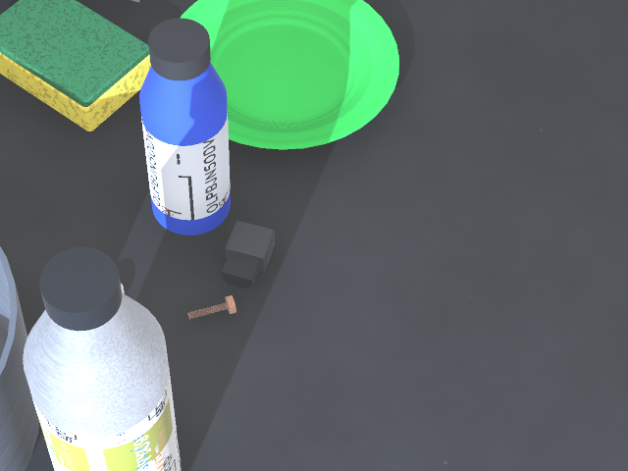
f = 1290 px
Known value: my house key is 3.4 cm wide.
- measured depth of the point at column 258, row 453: 65.1 cm
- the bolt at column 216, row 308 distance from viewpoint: 69.3 cm
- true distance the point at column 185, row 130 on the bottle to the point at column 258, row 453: 16.7 cm
